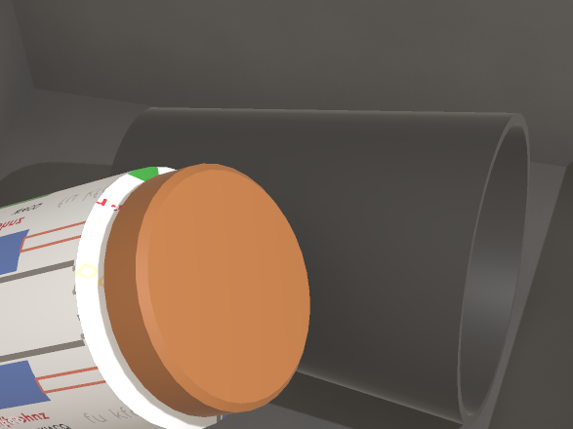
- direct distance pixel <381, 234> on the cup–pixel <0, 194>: 190 mm.
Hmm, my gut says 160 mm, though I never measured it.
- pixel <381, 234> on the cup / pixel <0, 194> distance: 190 mm.
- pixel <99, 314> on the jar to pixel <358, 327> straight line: 86 mm.
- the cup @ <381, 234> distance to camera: 492 mm.
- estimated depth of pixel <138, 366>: 441 mm.
